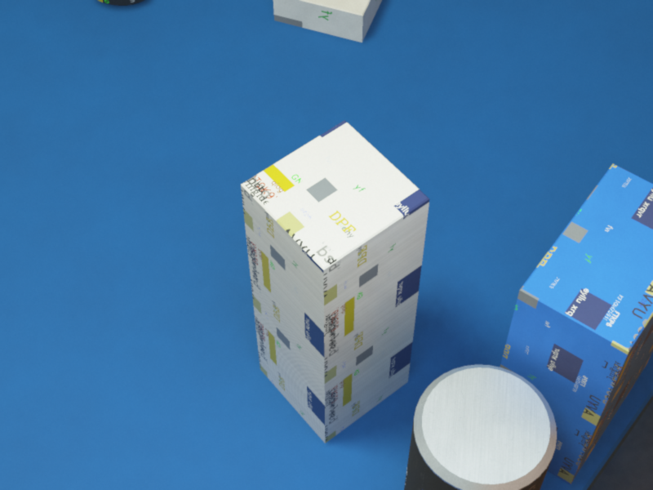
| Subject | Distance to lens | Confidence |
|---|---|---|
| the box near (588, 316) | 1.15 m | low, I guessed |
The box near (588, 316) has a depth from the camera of 0.56 m.
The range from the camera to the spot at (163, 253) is 0.78 m.
